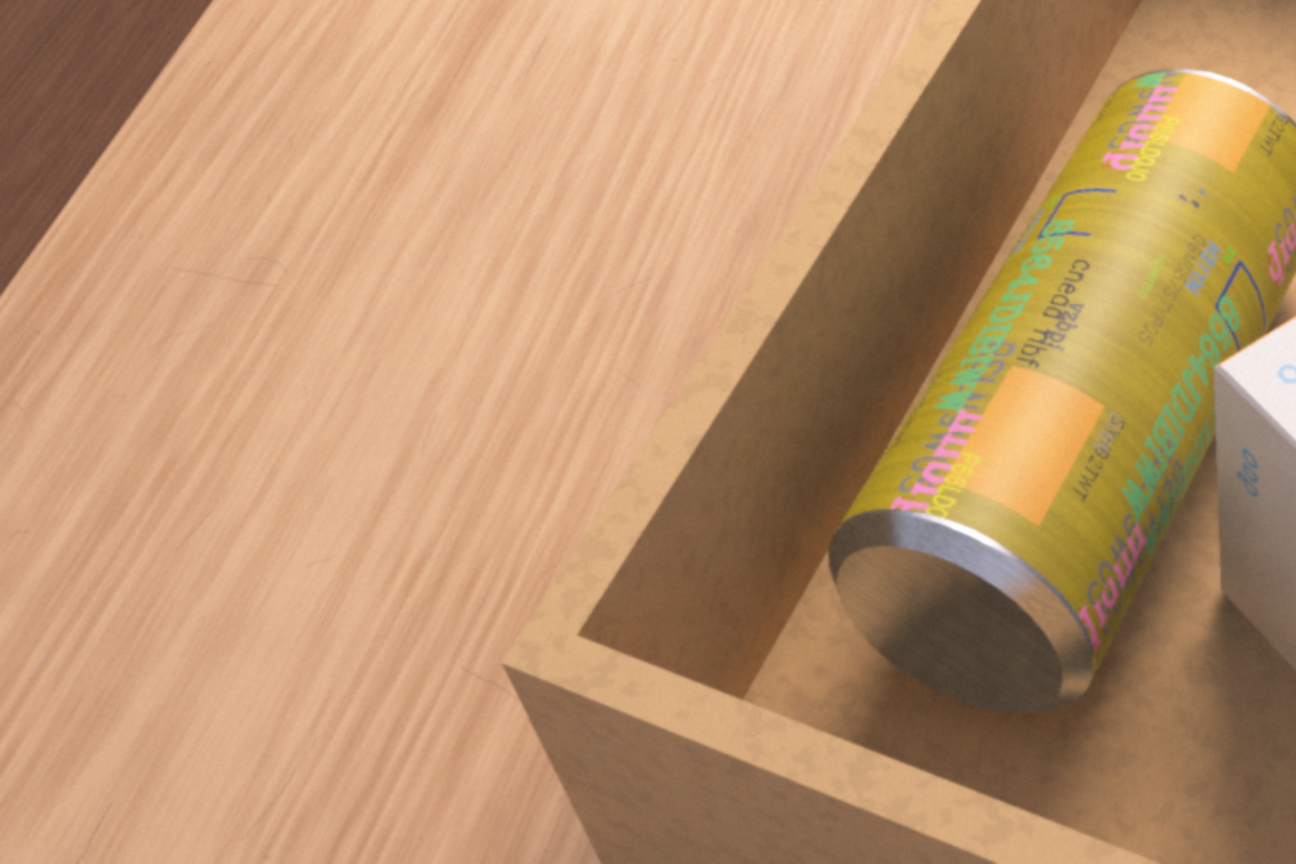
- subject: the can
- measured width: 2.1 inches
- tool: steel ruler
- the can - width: 2.1 inches
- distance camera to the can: 16.1 inches
